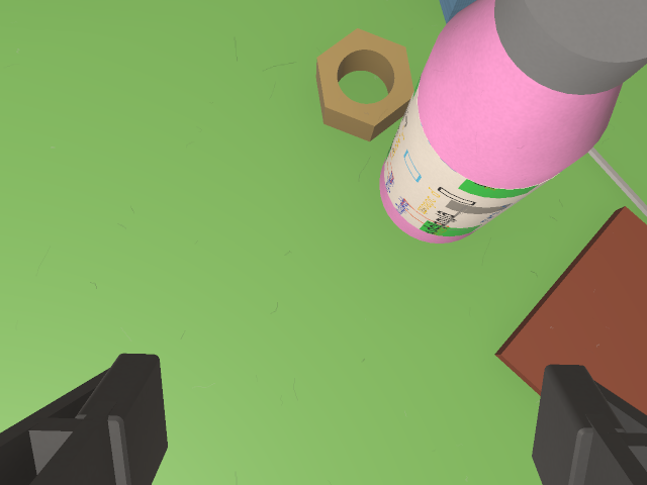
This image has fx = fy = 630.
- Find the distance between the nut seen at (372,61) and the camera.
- 231mm
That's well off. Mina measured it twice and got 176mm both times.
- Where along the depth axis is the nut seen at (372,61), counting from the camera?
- 176mm
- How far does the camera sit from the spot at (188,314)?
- 170mm
